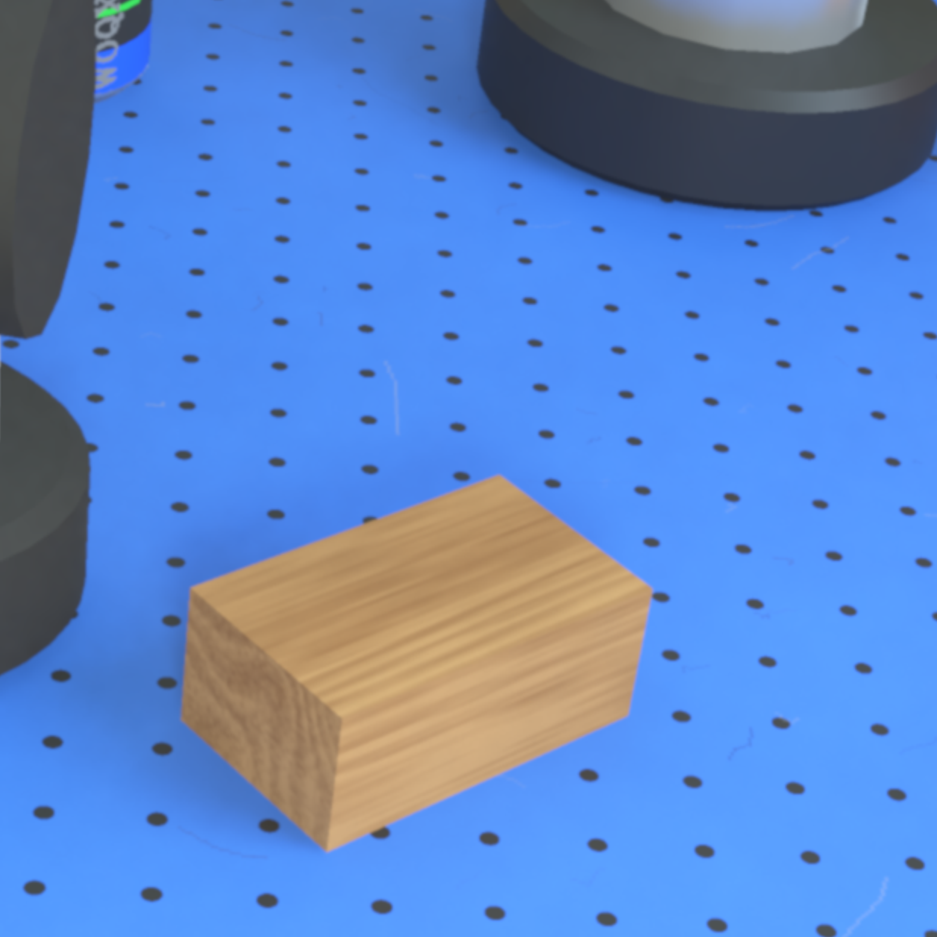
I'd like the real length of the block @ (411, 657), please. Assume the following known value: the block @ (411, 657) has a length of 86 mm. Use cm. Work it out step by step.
Real size = 8.6 cm (from the question)
No estimate is needed, so the answer is 8.6 cm.
